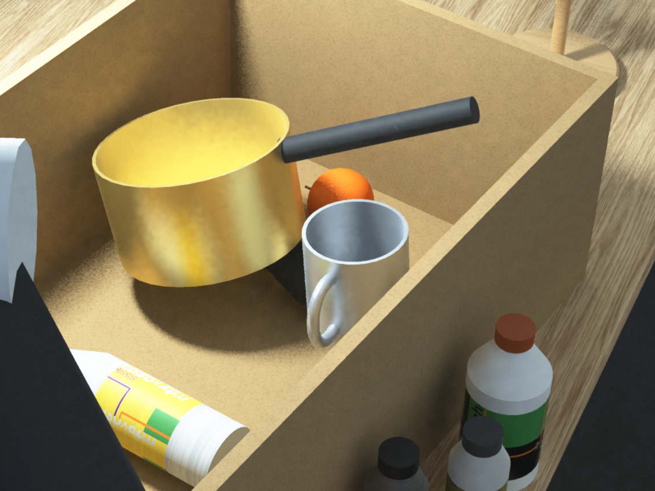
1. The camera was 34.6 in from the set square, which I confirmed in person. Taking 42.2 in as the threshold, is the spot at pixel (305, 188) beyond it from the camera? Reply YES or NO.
YES.
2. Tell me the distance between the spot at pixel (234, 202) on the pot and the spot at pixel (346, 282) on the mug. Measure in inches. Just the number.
5
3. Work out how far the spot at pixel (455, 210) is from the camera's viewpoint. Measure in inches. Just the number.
64
